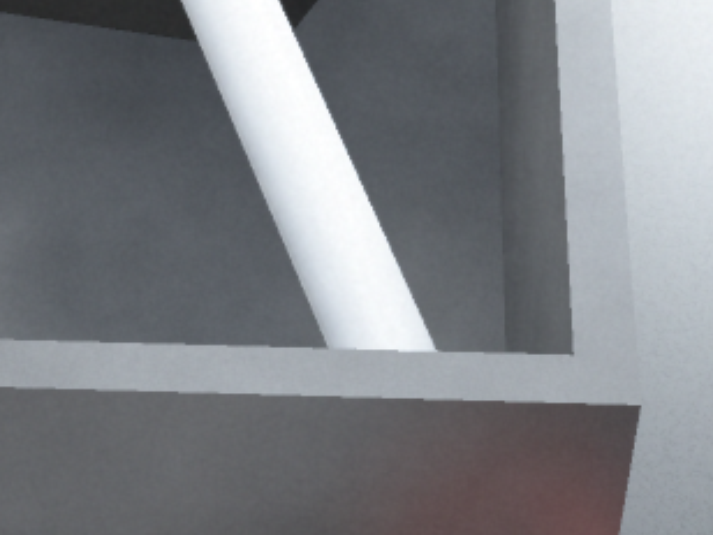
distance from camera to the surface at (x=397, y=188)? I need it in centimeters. 81.5 cm
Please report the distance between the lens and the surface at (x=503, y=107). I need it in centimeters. 81.5 cm
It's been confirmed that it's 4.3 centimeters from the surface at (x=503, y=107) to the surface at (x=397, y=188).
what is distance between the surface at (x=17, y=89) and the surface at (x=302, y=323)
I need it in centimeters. 14.4 cm
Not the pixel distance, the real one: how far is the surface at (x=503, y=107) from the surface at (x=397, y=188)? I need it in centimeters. 4.3 cm
